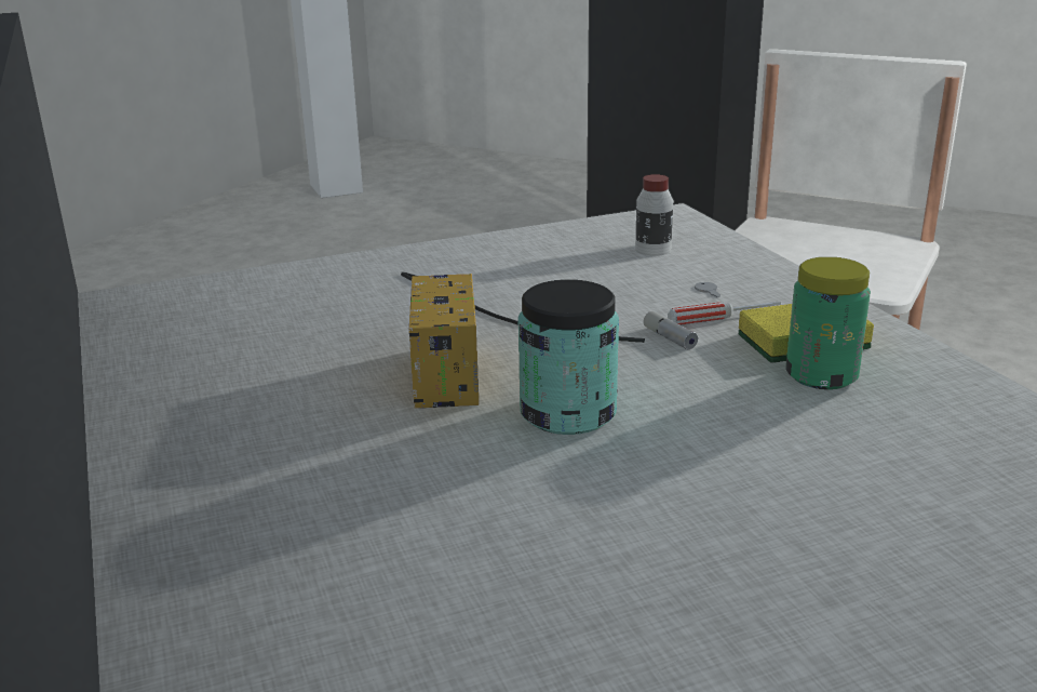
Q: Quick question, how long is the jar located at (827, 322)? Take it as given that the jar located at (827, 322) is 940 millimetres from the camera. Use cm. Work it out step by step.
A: Distance = 94.0 cm (your figure)
Edge pixels: (821, 389), (835, 258)
Apparent span = √((835 - 821)² + (389 - 258)²) = 132 px
Focal length ≈ 1040 px
True span = distance × apparent span / focal length = 94.0 × 132 / 1040 = 11.9 cm
